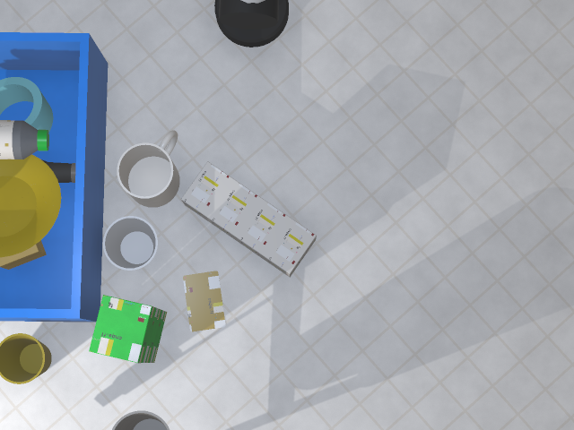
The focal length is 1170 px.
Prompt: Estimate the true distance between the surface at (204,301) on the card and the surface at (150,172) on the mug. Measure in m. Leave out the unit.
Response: 0.21

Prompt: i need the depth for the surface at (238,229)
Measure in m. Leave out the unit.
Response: 1.72

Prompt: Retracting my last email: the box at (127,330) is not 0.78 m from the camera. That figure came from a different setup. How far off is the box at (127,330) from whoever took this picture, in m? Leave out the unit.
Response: 1.58

